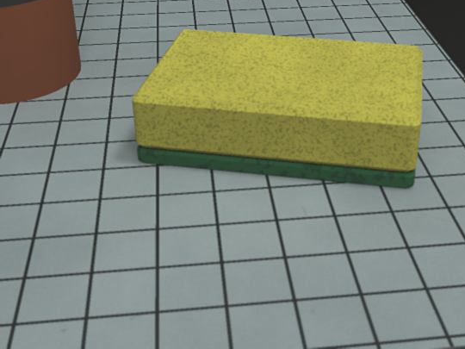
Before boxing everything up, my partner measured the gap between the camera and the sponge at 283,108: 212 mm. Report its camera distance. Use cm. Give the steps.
Distance from the camera = 21.2 cm (your figure)
There's nothing to calculate: the depth is 21.2 cm.
